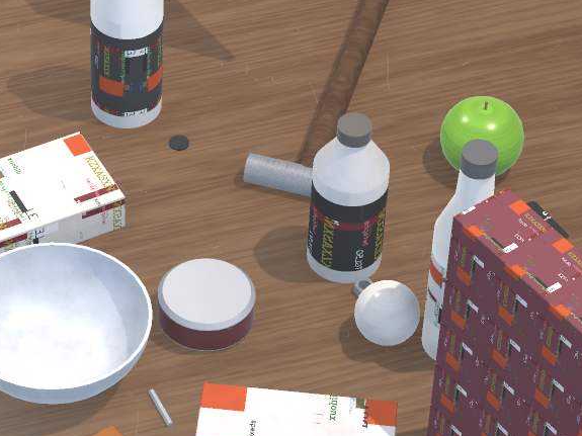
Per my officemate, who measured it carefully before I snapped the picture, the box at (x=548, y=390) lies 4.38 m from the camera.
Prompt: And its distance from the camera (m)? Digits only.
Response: 4.38

